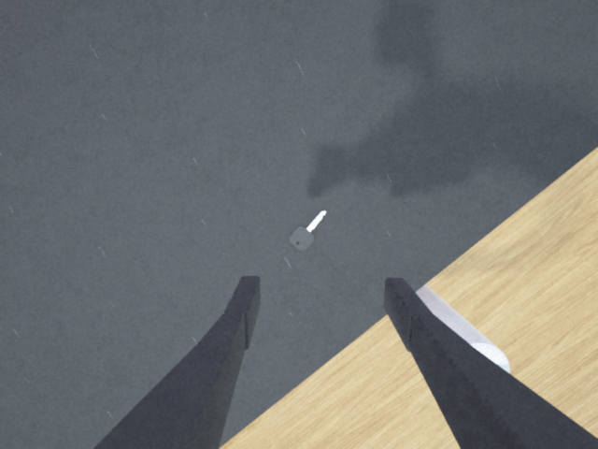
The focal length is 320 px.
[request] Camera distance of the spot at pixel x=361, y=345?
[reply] 1.292m
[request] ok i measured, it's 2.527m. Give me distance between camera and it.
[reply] 2.527m
